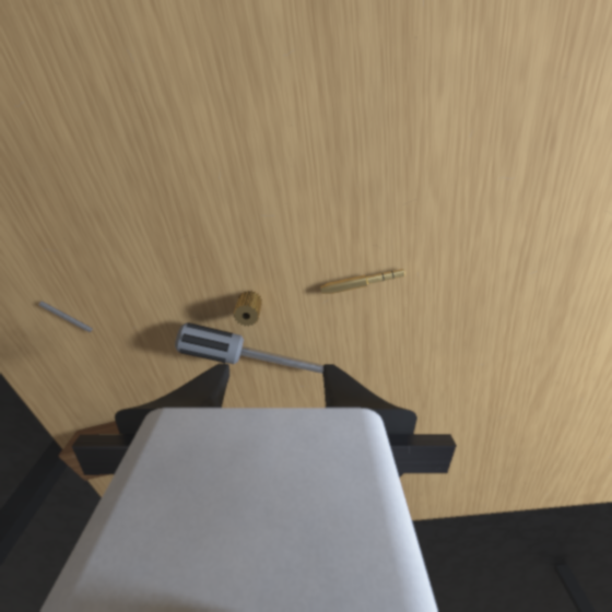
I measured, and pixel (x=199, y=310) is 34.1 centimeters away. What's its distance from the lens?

34.1 centimeters

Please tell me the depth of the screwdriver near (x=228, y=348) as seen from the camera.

32.9 centimeters

